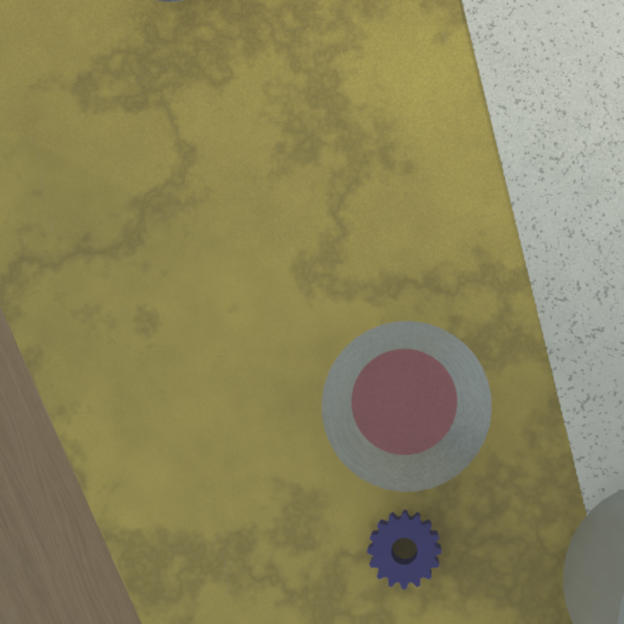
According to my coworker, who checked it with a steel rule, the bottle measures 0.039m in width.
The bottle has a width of 0.039m.
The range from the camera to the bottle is 0.192m.
